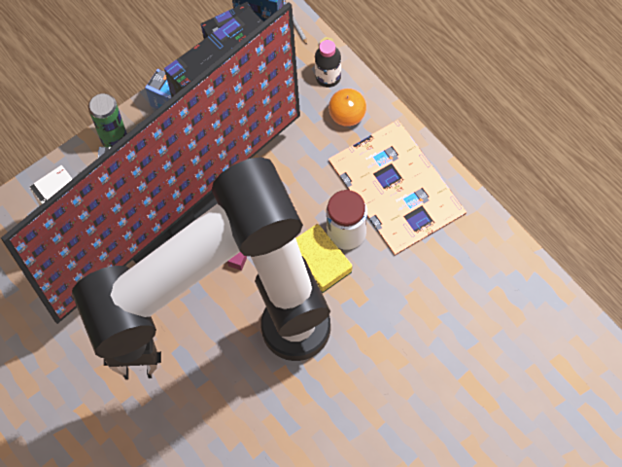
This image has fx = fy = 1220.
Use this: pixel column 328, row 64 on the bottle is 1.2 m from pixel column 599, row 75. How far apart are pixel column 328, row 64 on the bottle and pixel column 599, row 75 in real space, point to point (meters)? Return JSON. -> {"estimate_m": 1.2}
